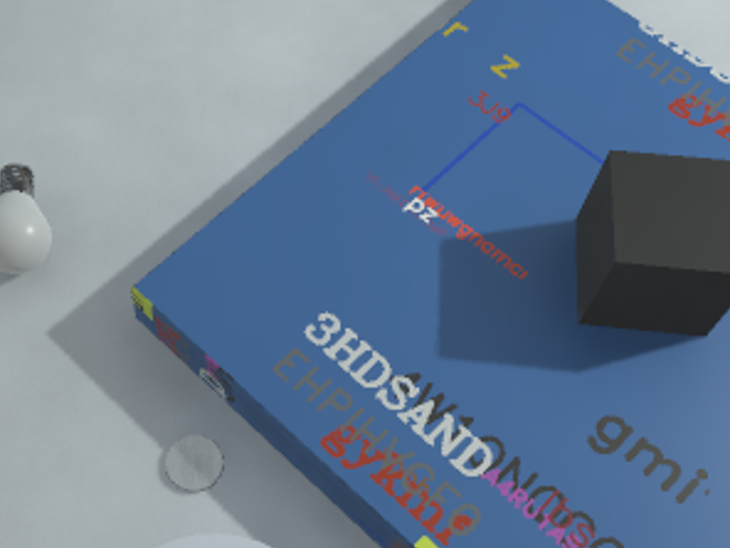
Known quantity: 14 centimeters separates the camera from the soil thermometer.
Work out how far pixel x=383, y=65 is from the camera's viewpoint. ~41.9 centimeters
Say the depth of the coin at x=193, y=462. ~33.3 centimeters
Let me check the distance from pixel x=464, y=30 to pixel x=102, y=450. ~19.4 centimeters
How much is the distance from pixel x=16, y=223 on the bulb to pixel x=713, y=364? ~21.9 centimeters
